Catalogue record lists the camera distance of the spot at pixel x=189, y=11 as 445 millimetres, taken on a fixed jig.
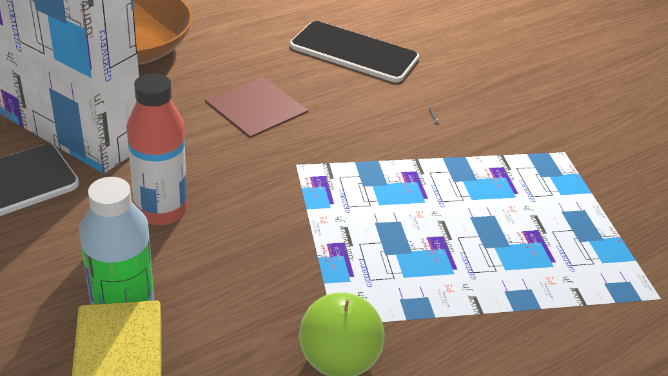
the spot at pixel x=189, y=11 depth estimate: 445 millimetres.
